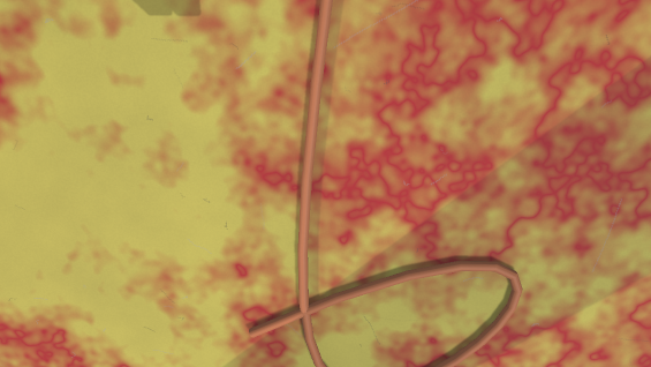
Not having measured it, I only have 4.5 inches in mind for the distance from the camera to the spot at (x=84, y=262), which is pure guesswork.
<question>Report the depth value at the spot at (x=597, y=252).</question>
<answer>approximately 9.3 inches</answer>
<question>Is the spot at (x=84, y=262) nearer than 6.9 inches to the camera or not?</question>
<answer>no</answer>
